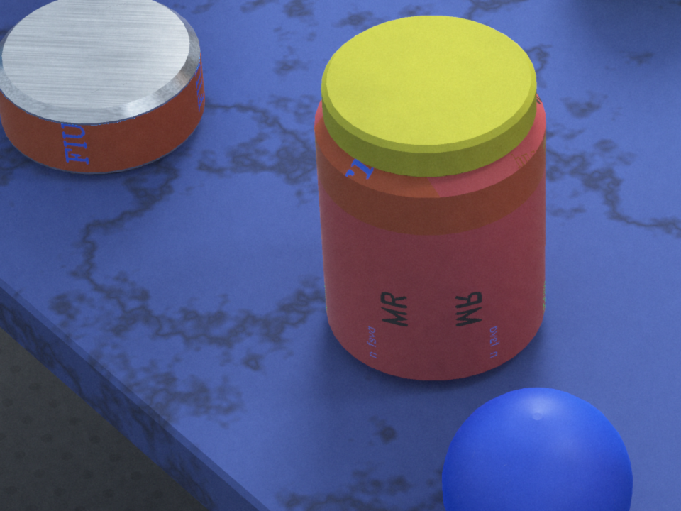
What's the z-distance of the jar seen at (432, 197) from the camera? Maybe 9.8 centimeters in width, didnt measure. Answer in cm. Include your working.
Physical size ≈ 8.3 cm
Edge pixels: (318, 198), (545, 198)
Apparent size = 545 - 318 = 227 px
Focal length ≈ 2940 px
Distance = focal length * physical size / apparent size = 2940 * 8.3 / 227 = 107.5 cm
